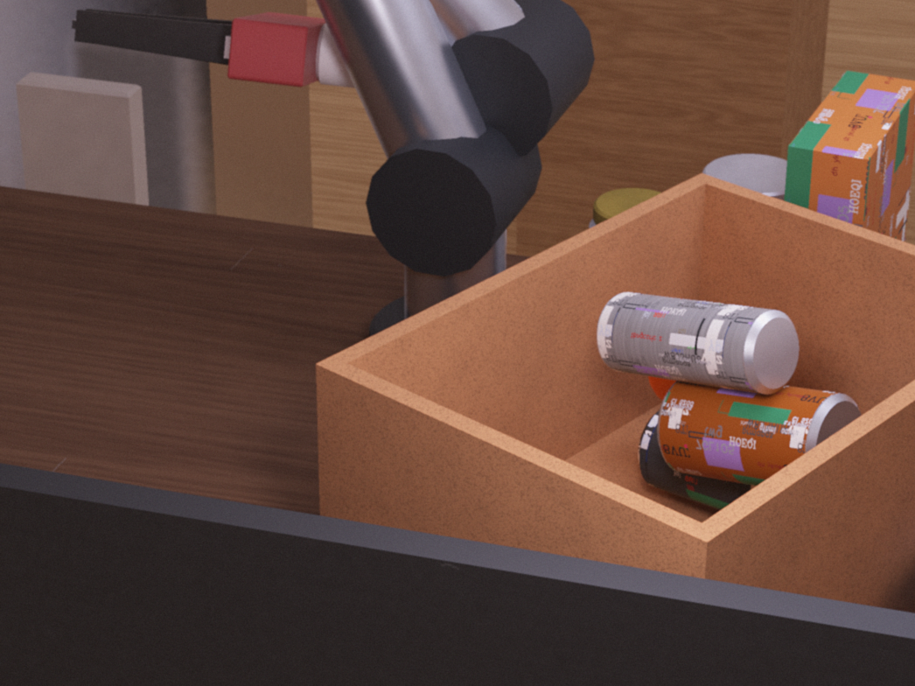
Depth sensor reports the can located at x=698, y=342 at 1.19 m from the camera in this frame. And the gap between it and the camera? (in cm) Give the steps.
Distance from the camera = 119.0 cm, as given
So the depth is 119.0 cm.
